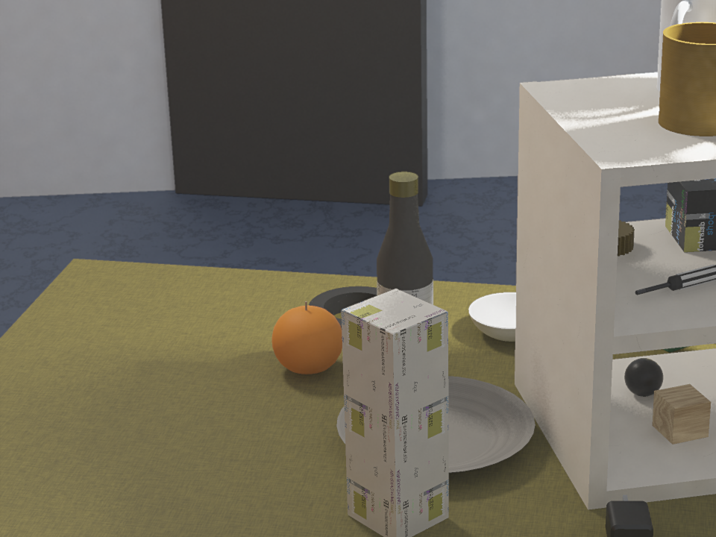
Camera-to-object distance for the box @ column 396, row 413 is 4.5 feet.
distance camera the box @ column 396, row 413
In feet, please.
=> It's 4.5 feet away.
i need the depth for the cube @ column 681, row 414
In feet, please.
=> 5 feet from the camera.
